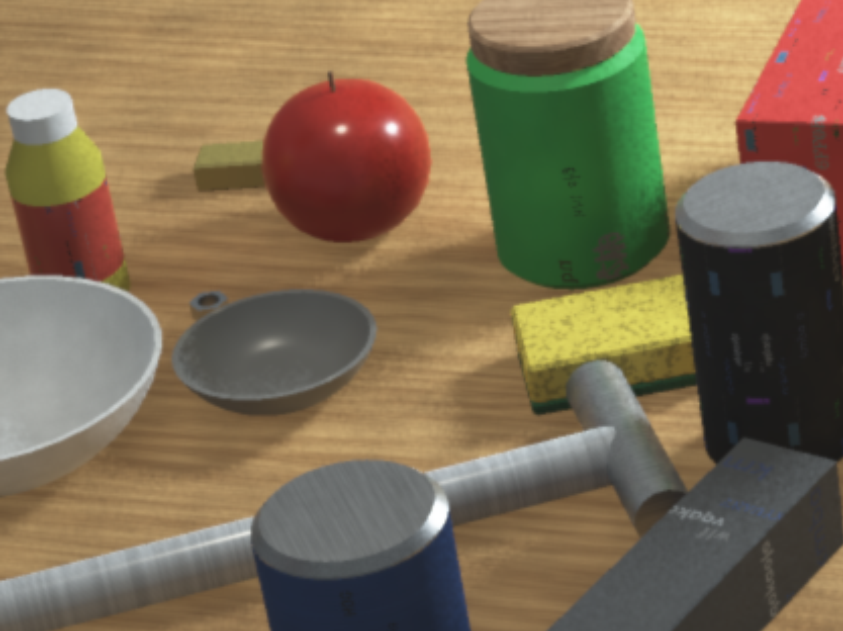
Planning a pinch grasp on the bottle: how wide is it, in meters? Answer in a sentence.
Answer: In reality, the bottle is 0.04m wide.
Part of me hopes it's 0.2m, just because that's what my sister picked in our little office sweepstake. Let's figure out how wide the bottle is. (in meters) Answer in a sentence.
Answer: The bottle measures 0.04m across.
